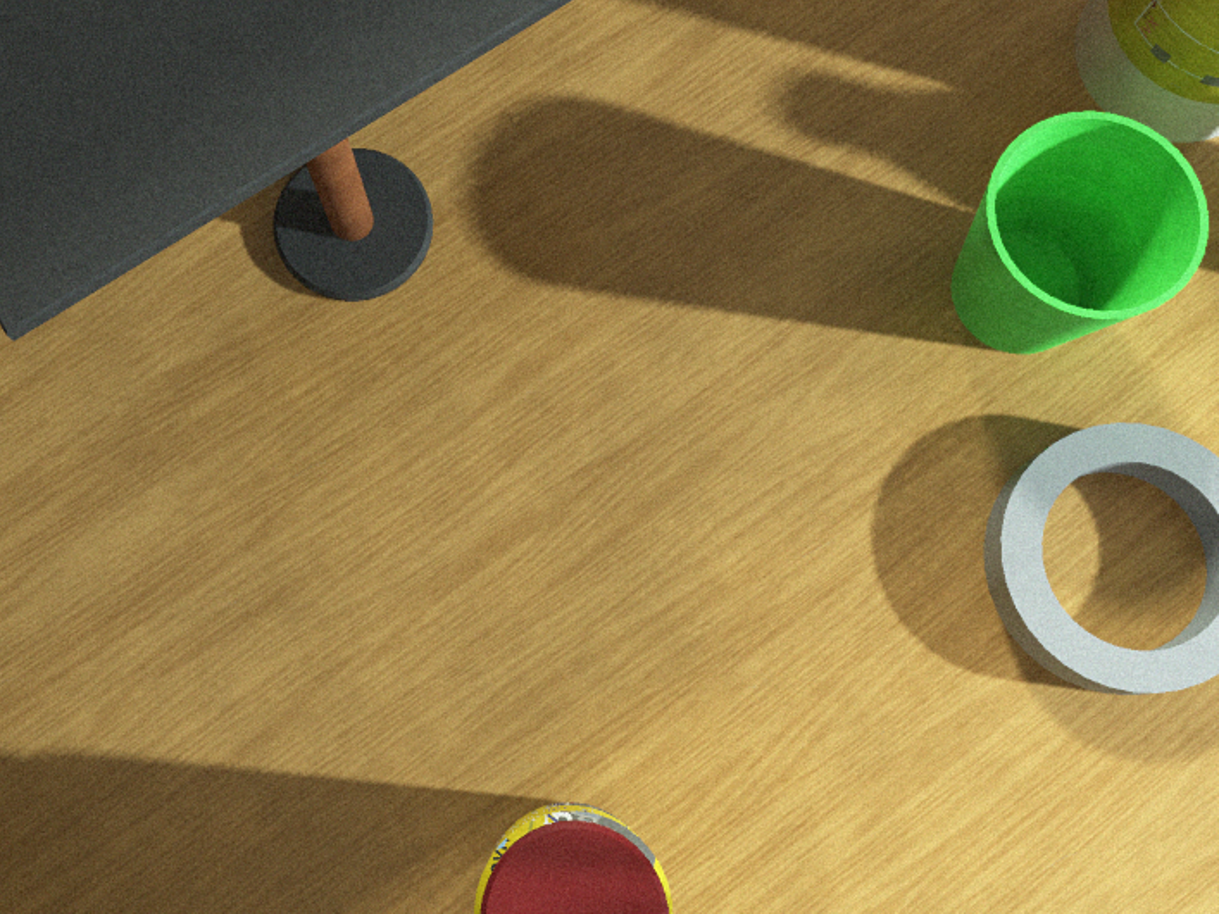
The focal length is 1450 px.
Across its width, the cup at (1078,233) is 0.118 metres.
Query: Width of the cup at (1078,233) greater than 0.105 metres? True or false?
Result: True
